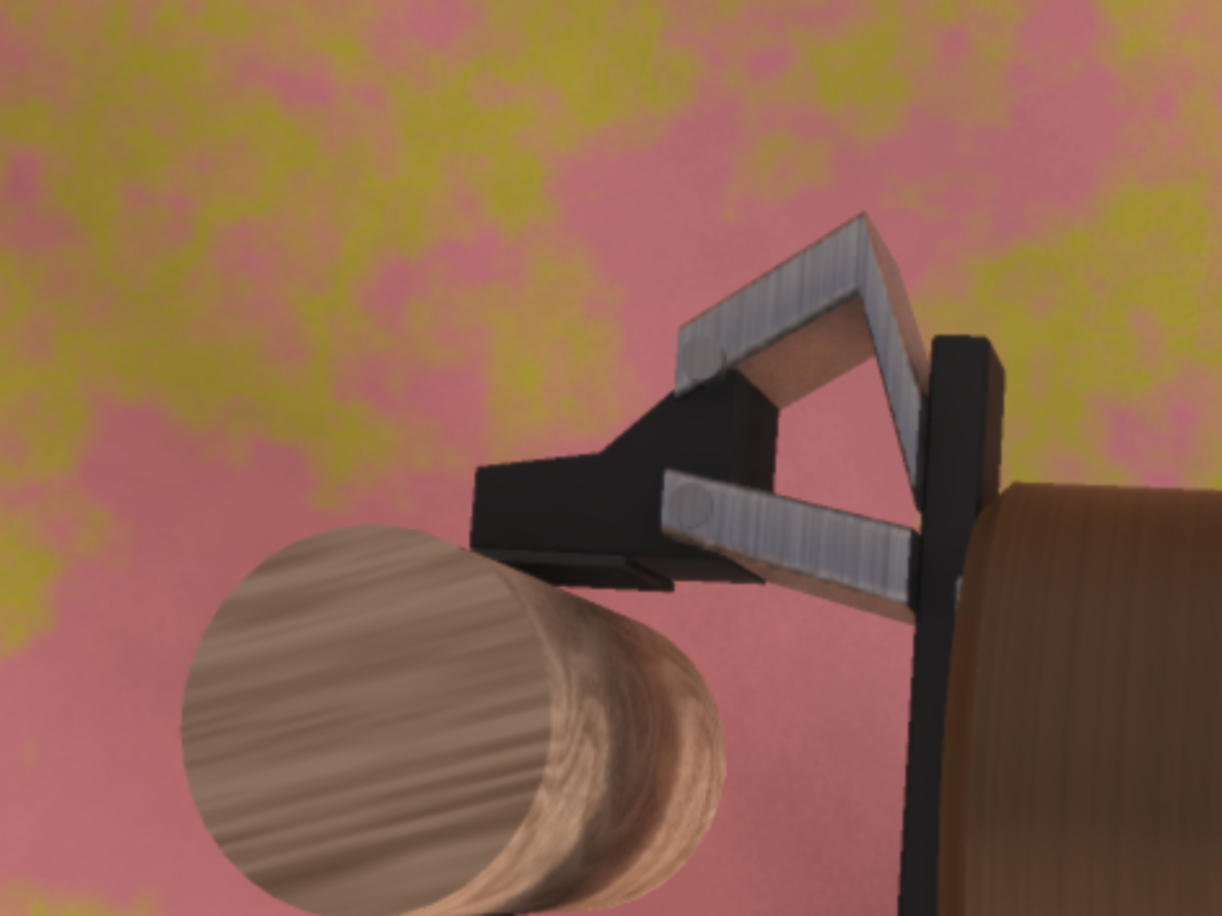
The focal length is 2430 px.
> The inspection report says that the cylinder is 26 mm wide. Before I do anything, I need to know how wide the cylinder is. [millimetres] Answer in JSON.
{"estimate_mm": 26}
